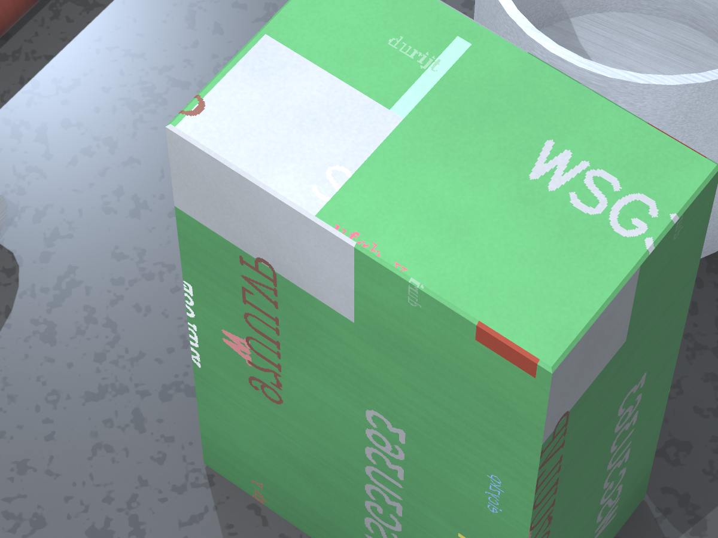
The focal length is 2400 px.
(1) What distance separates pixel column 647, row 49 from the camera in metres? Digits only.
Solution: 0.709
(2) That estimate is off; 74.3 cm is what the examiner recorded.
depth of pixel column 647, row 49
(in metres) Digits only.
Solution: 0.743
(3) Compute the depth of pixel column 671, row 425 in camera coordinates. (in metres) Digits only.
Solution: 0.678
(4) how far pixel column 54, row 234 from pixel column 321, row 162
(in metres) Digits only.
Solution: 0.203
